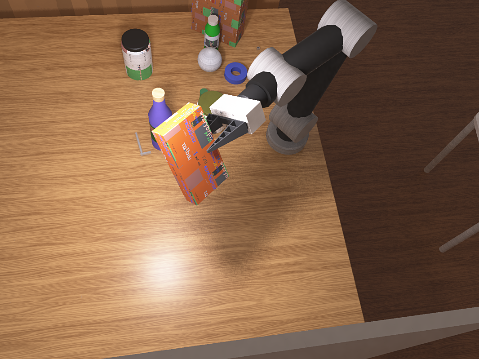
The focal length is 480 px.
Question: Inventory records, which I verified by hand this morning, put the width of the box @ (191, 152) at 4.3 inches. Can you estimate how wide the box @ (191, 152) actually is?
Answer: 4.3 inches wide.

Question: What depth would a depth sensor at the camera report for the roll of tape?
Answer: 65.9 inches from the camera.

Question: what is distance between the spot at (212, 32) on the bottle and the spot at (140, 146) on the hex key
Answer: I get 18.4 inches.

